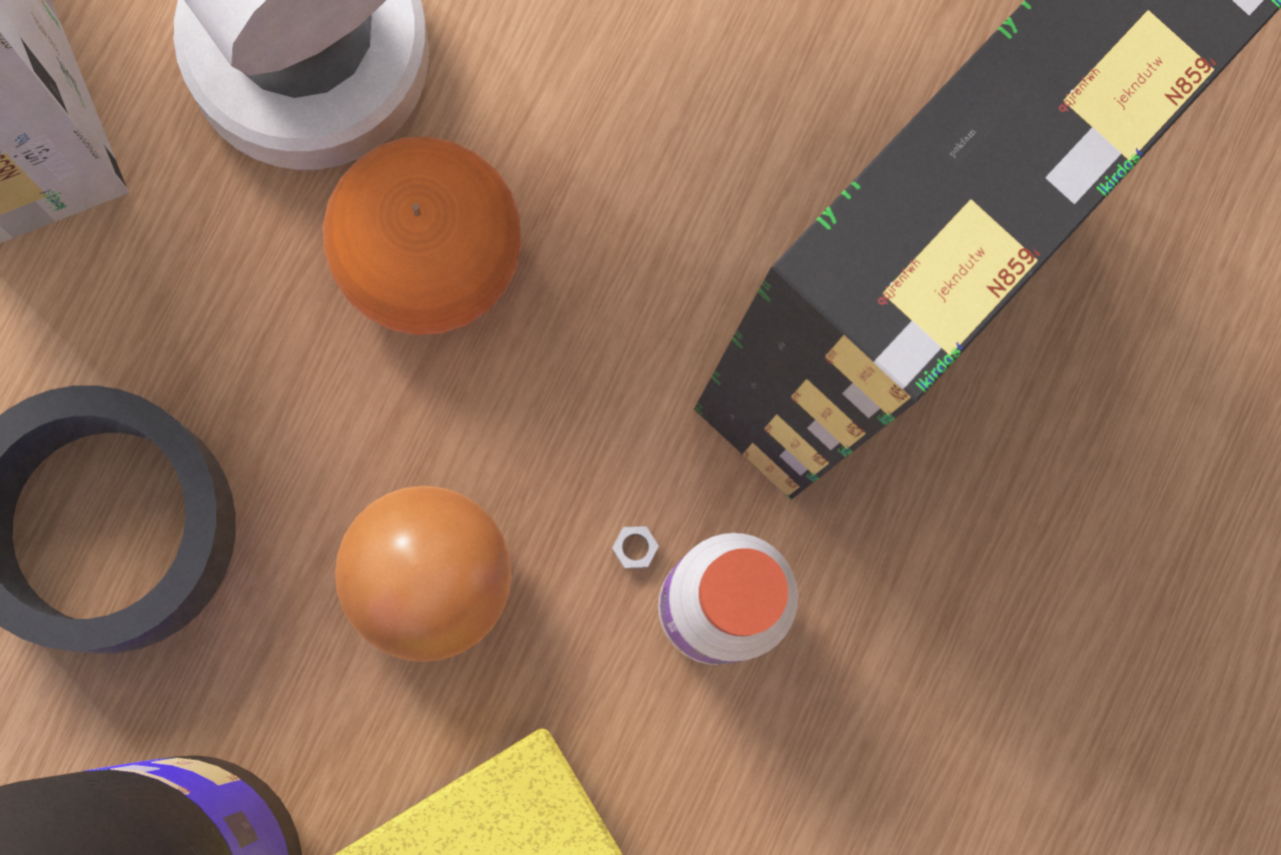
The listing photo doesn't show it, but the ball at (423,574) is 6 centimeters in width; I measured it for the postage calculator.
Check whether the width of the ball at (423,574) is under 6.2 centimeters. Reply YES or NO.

YES

